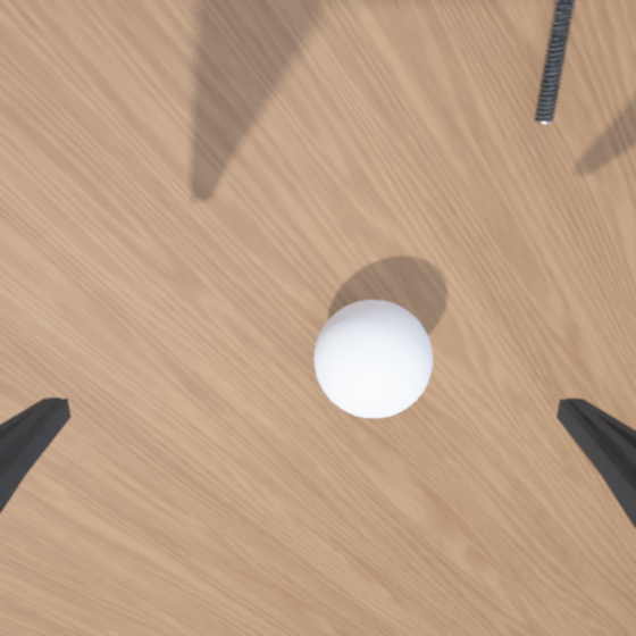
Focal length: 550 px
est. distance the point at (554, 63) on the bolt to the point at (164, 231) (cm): 13
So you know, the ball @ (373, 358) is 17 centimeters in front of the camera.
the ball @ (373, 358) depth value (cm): 17
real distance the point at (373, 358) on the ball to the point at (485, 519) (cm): 15
